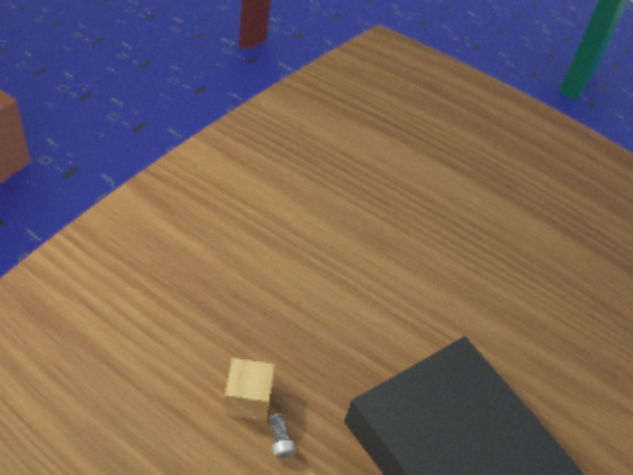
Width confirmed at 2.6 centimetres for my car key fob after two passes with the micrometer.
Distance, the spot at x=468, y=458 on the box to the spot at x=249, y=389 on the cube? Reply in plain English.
Approximately 15.6 centimetres.
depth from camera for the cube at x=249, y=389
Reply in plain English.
That's 40.2 centimetres.
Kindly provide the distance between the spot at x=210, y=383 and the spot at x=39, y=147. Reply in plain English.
Somewhere around 169.4 centimetres.
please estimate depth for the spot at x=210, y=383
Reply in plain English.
Looks like 43.4 centimetres.
